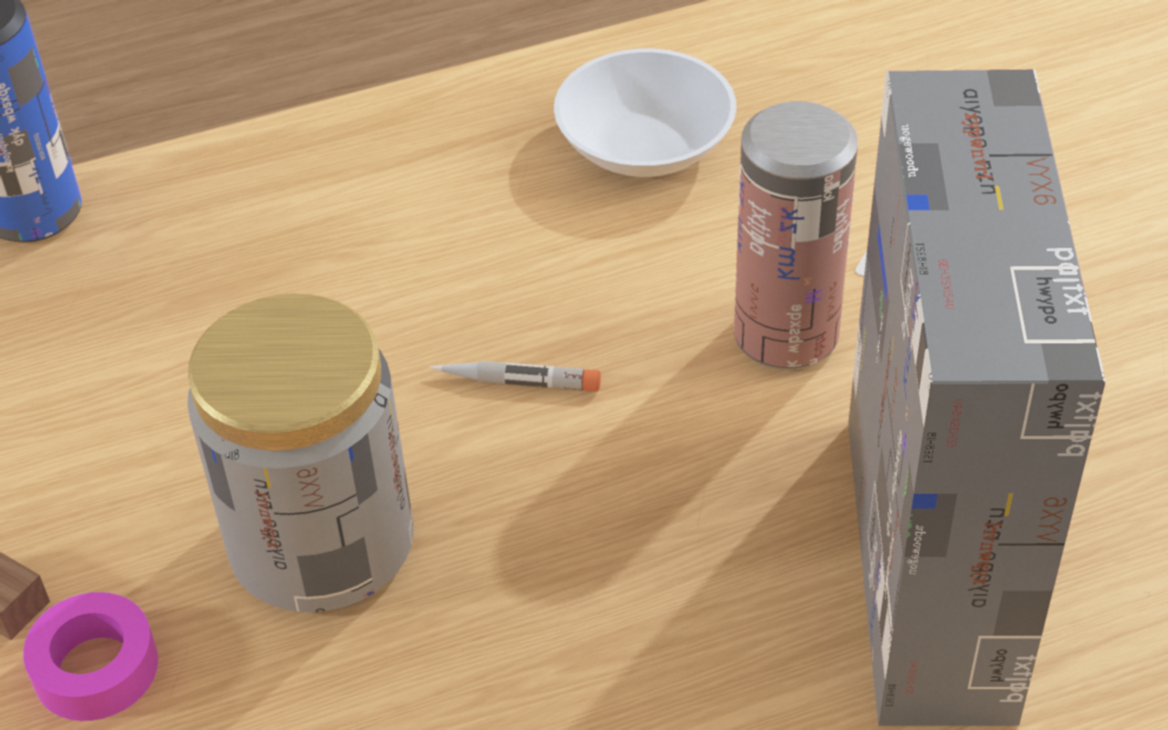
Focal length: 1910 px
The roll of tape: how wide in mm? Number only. 54
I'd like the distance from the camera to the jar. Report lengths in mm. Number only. 780
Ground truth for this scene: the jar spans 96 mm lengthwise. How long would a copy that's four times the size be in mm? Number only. 384
